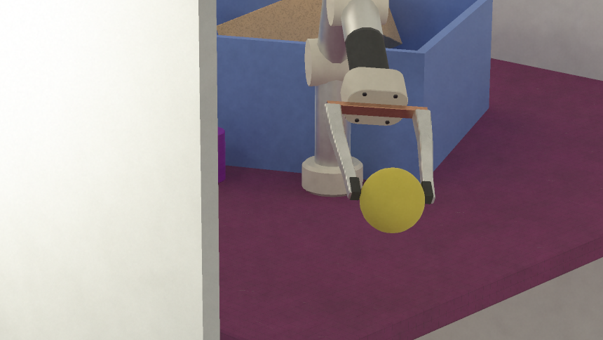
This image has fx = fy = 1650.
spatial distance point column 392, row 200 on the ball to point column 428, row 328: 0.14 m
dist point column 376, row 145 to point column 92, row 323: 0.63 m
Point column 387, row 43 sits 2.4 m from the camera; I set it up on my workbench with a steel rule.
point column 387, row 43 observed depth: 2.4 m
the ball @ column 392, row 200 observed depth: 1.67 m
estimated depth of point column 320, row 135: 2.05 m
